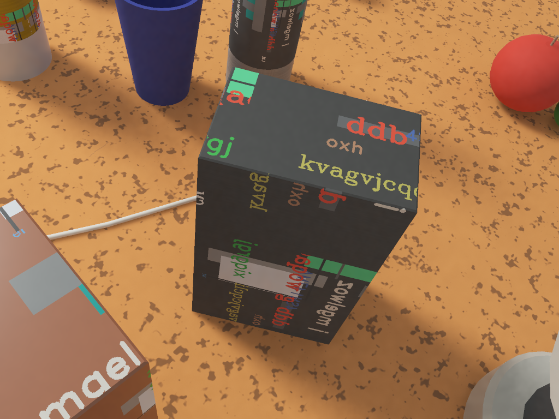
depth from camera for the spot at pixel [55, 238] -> 14.6 in.
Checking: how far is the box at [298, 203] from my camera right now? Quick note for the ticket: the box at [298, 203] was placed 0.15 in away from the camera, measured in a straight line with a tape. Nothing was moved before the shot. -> Roughly 9.2 in. The 0.15 in figure must have the wrong number or unit.
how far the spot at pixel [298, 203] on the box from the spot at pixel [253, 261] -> 2.5 in.
